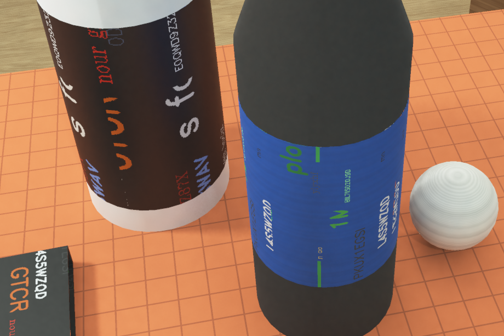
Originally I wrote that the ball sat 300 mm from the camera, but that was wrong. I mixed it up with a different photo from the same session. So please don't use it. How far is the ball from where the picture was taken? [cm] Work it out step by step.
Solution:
Physical size ≈ 3.8 cm
Opposite edges: (413, 185), (493, 225)
Size in the image = √((493 − 413)² + (225 − 185)²) = 89 px
Focal length ≈ 850 px
Distance from the camera = focal length × physical size ÷ size in the image = 850 × 3.8 ÷ 89 = 36.3 cm
